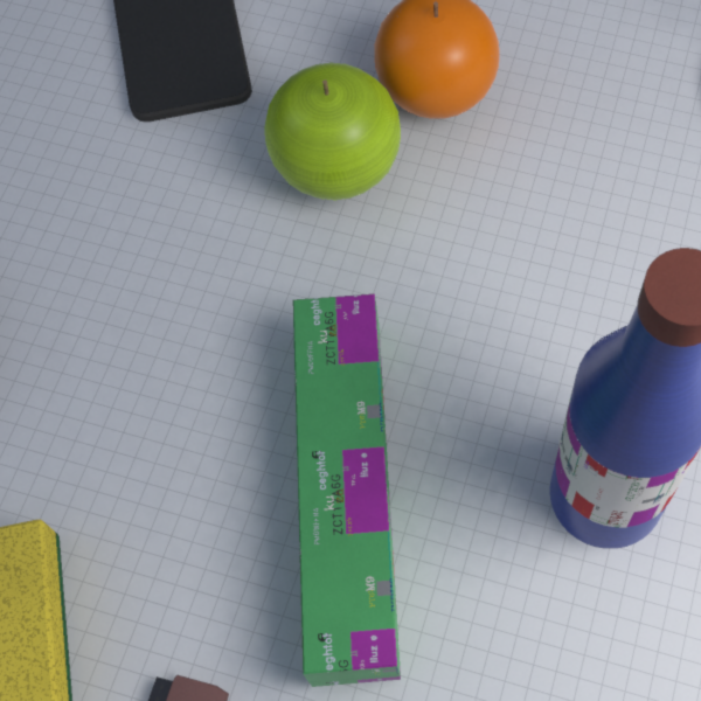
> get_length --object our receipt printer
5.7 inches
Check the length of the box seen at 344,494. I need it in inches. 7.7 inches
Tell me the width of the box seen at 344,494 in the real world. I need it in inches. 1.7 inches
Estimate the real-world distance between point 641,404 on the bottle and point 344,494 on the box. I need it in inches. 7.1 inches
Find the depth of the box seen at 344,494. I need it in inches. 22.2 inches
